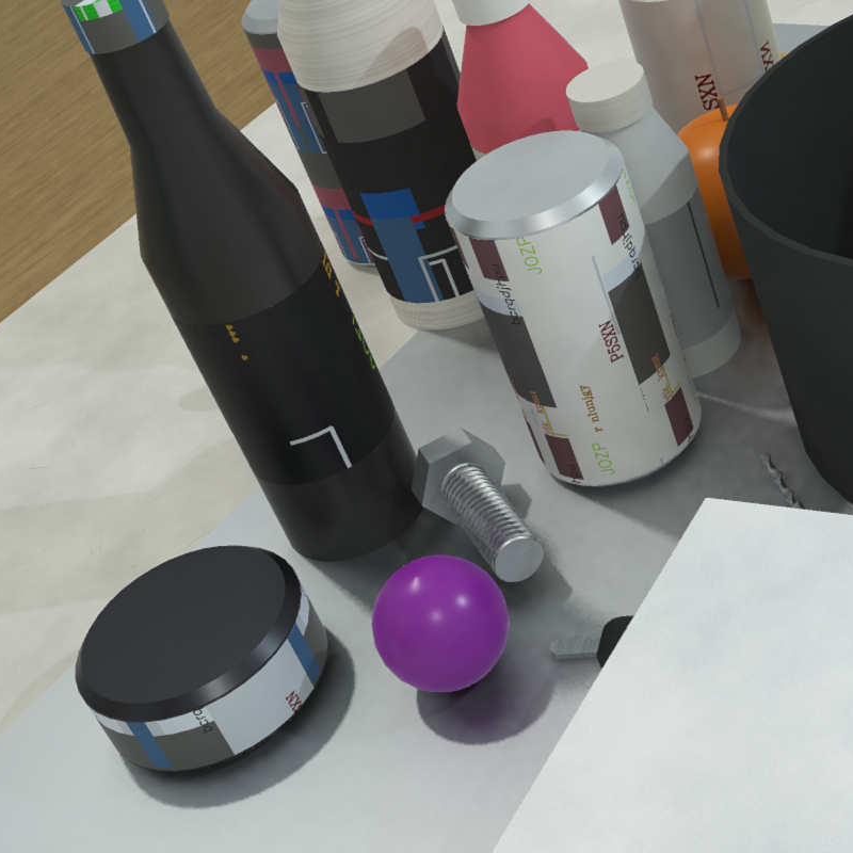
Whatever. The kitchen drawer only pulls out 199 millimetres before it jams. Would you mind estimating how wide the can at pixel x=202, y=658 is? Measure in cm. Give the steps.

Distance ~ 61.0 cm
Endpoints: (94, 716), (311, 601)
Size in pixels = sqrt((311 - 94)**2 + (716 - 601)**2) = 246 px
Focal length ~ 1760 px
Actual size = distance * size in pixels / focal length = 61.0 * 246 / 1760 = 8.5 cm
